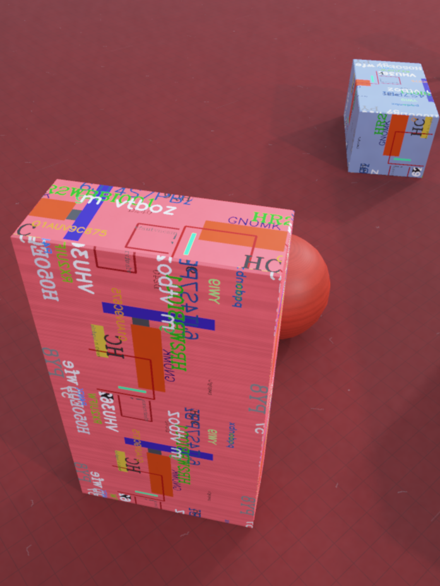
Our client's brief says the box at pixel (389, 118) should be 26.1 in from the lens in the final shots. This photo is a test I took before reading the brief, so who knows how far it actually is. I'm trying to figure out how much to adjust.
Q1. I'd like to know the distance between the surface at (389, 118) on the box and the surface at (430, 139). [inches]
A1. 1.7

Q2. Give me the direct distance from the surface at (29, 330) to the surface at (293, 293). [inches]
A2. 7.1

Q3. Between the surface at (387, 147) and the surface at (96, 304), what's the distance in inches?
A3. 15.9

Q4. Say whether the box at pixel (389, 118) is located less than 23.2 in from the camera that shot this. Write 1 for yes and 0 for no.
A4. 1

